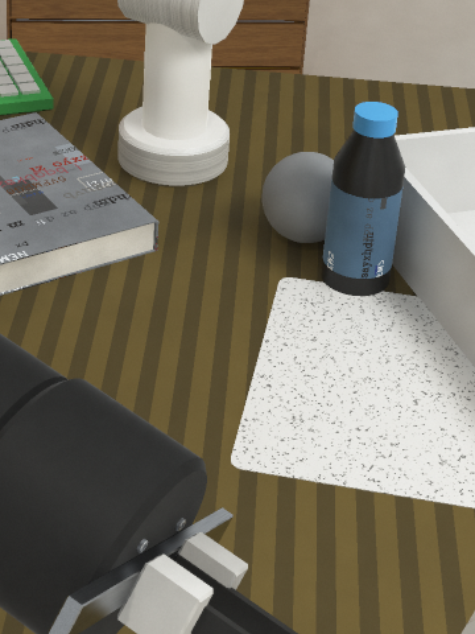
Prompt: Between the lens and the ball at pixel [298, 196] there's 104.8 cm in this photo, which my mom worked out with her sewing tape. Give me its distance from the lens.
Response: 104.8 cm

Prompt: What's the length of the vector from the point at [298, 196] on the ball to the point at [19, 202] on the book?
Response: 20.8 cm

